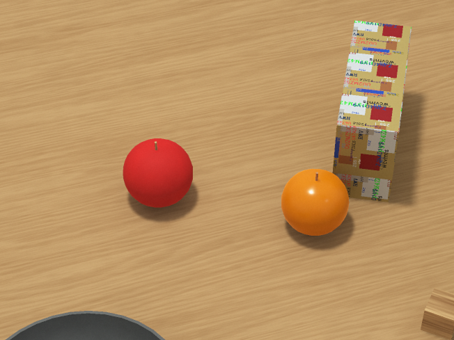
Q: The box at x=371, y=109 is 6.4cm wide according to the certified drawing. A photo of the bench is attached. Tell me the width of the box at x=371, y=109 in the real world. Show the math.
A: Actual size = 6.4 cm, as given
So the width is 6.4 cm.
